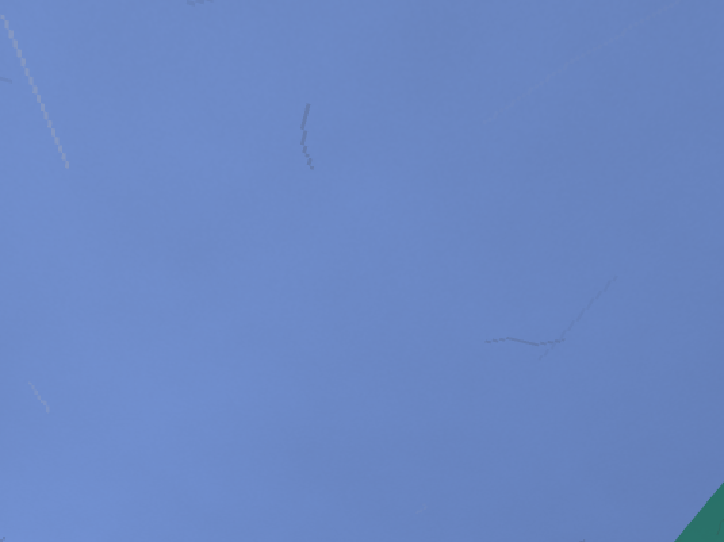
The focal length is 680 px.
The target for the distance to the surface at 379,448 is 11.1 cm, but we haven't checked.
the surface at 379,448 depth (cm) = 14.6
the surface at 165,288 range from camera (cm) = 12.4
